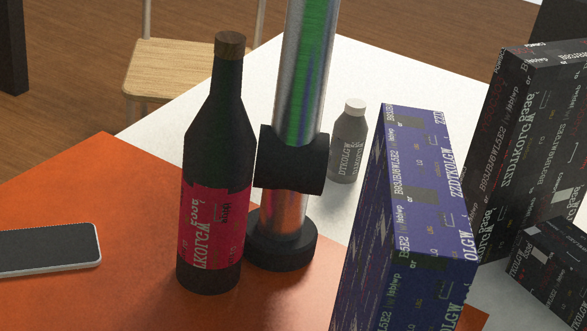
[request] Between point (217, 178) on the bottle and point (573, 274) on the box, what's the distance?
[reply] 43.7 cm
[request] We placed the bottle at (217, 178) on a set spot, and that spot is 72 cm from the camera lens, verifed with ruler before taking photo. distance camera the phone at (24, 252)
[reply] 81.4 cm
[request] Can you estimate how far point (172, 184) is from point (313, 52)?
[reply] 32 cm
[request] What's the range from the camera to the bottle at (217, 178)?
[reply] 72 cm
